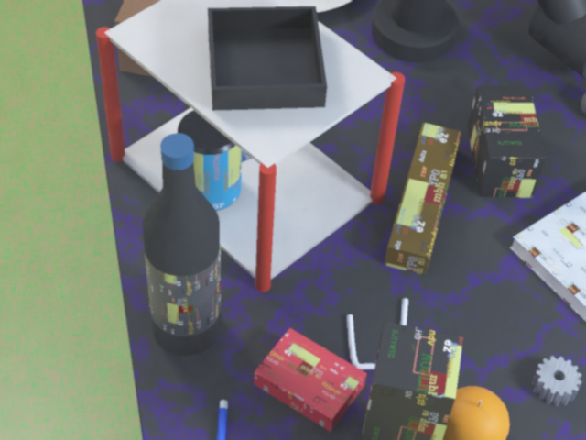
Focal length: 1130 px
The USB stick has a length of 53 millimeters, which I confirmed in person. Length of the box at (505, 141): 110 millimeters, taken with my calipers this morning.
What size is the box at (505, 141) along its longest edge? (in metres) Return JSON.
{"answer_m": 0.11}
